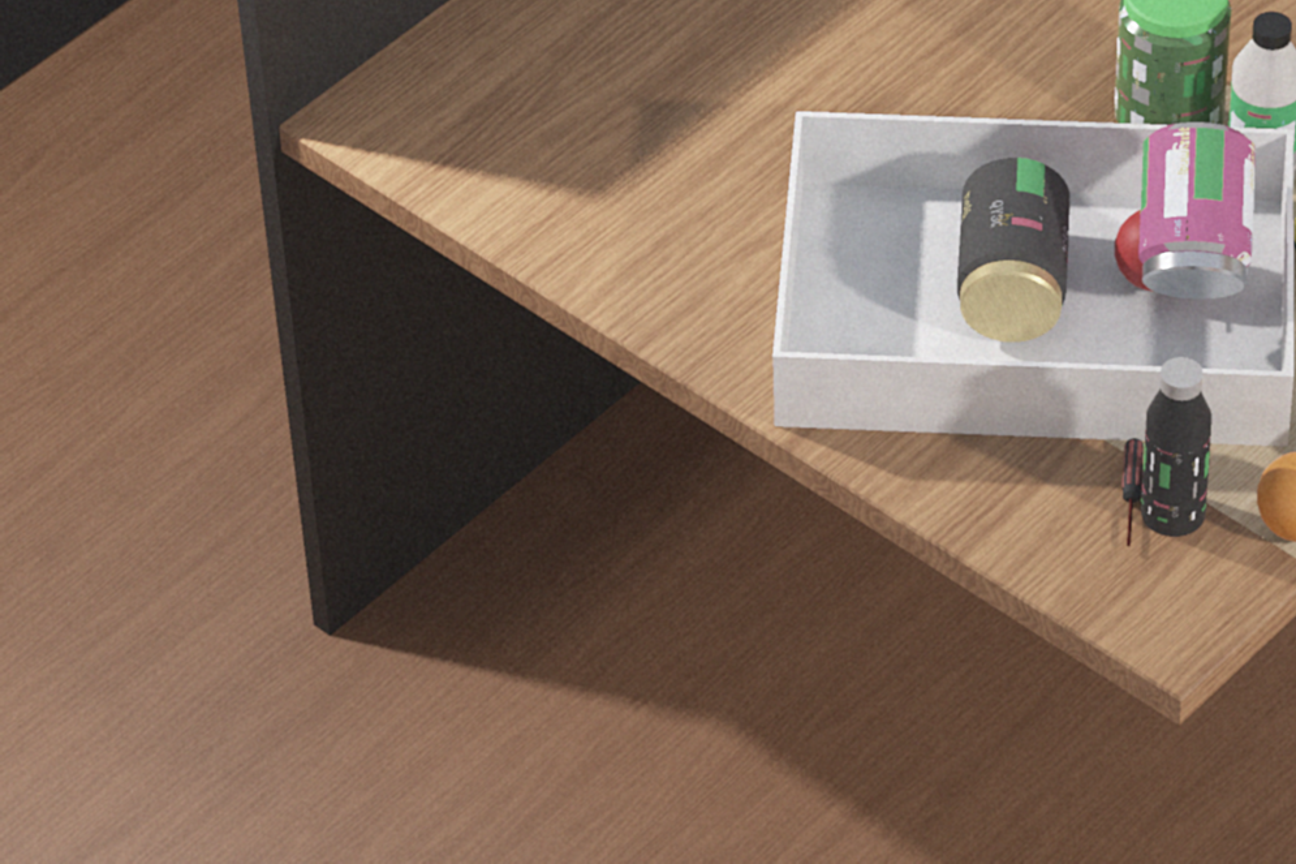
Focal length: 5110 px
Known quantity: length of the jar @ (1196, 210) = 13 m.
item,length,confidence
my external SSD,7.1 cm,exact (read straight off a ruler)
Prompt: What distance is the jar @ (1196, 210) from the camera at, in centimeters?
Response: approximately 376 cm

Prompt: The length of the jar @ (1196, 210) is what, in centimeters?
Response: That 13 m doesn't fit this picture. I'd estimate 13 cm.

